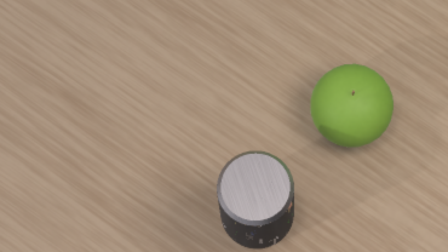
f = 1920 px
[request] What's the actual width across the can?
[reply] 7 centimeters
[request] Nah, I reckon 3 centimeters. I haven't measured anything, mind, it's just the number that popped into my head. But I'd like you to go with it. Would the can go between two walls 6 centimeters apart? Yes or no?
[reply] no
